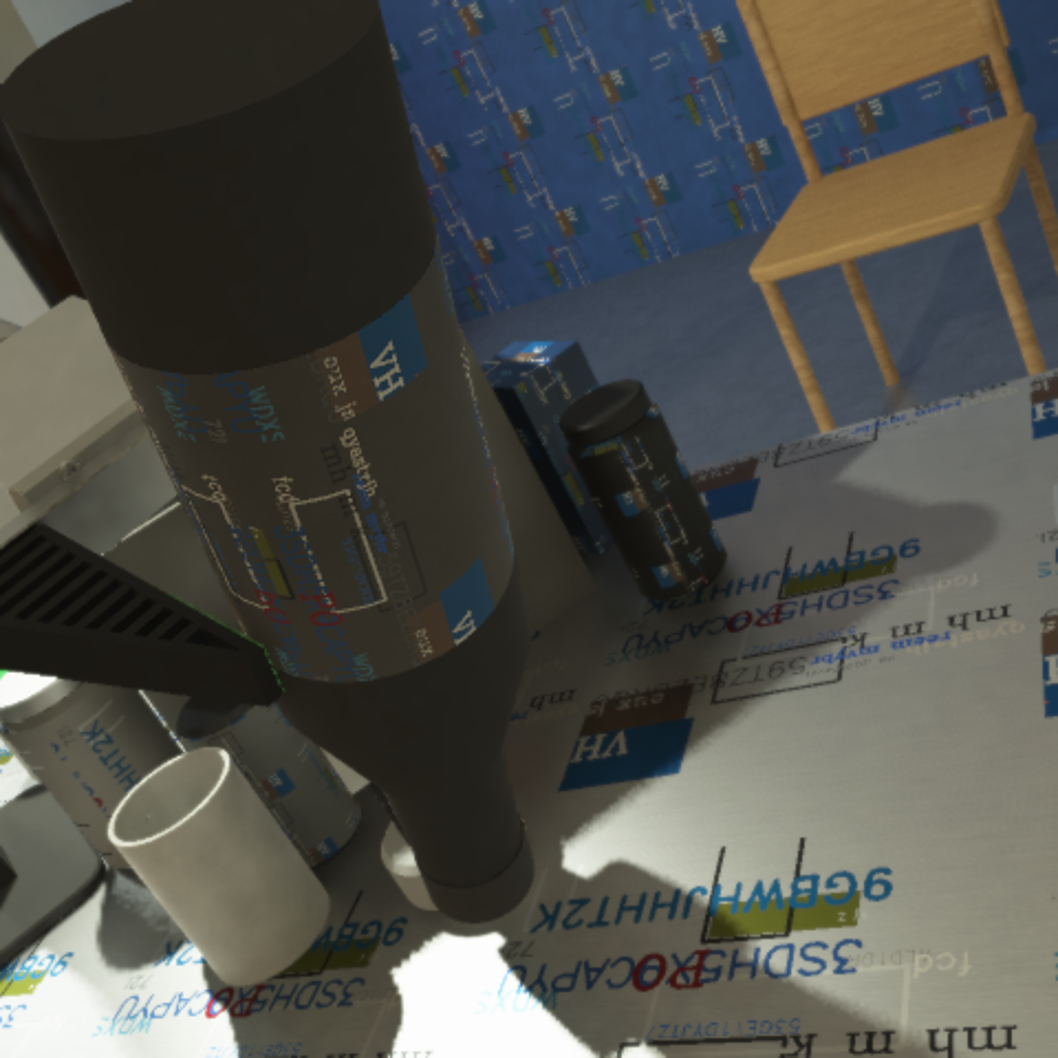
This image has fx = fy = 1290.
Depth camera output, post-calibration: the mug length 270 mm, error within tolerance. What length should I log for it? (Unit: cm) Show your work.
Actual span ≈ 27.0 cm (your figure)
There's nothing to calculate: the length is 27.0 cm.
